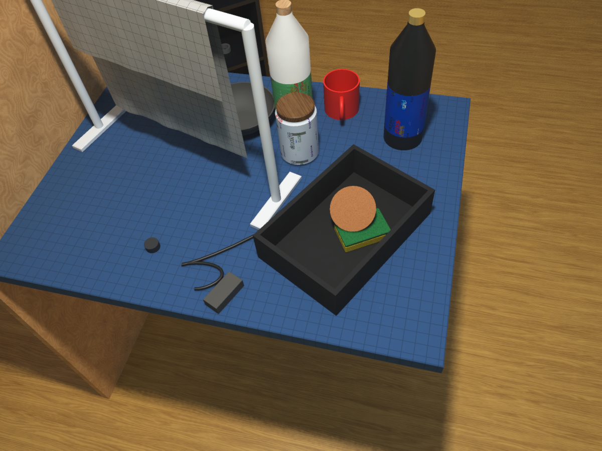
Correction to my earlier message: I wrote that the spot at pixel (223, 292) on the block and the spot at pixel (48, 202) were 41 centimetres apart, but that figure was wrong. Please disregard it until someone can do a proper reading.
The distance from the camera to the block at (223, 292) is 98.7 centimetres.
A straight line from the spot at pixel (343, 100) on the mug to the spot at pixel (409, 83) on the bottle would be 20.7 centimetres long.
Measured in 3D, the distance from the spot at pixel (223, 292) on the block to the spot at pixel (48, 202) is 49 centimetres.
